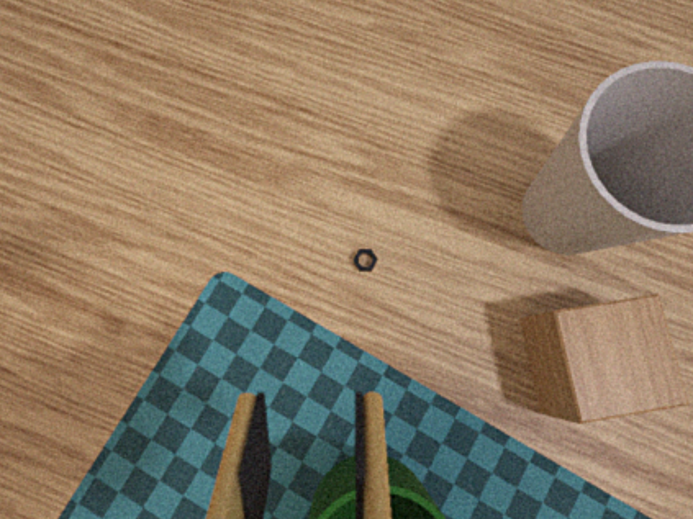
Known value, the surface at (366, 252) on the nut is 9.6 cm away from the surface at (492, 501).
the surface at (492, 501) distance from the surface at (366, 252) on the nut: 9.6 cm
